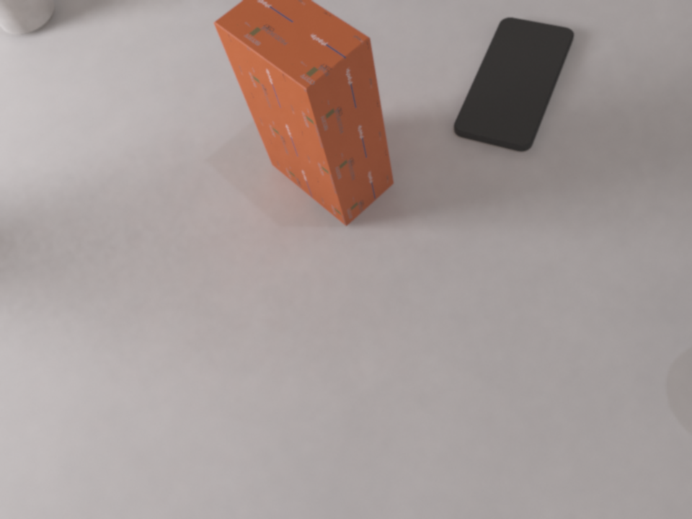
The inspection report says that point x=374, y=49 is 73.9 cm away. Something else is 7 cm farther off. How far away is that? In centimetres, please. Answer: That comes to 80.9 cm.
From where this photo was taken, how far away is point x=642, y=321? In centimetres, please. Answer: 55.5 cm from the camera.
